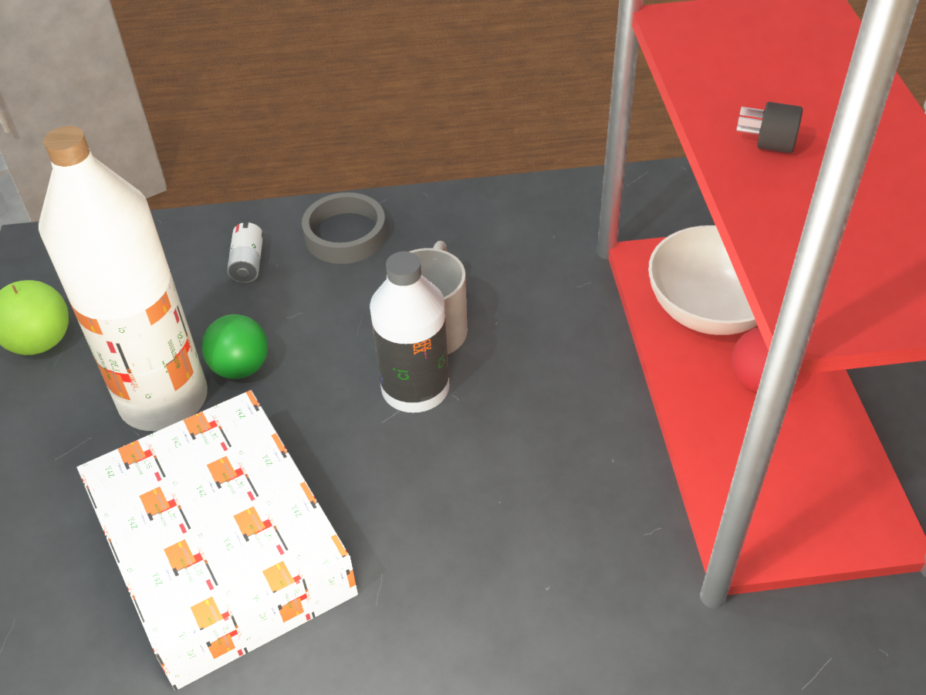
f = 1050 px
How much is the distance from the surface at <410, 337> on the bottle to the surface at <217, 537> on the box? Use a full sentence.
As the crow flies, the surface at <410, 337> on the bottle to the surface at <217, 537> on the box is 0.237 metres.
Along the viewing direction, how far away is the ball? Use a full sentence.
Seen from the camera, the ball lies at a depth of 1.001 metres.
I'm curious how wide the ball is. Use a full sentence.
The physical width of the ball comes out to 0.061 metres.
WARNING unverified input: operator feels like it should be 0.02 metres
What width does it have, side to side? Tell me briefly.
The width of the ball is 0.061 metres.
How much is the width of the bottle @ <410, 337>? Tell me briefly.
Measured across, the bottle @ <410, 337> comes to 0.065 metres.
